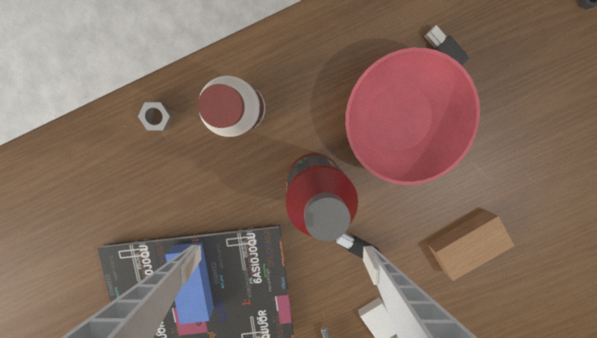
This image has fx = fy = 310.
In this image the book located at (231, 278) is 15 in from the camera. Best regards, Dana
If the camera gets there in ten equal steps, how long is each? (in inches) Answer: 1.5 in
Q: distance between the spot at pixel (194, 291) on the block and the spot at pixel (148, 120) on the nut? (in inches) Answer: 7.9 in
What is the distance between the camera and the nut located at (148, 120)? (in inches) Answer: 13.7 in
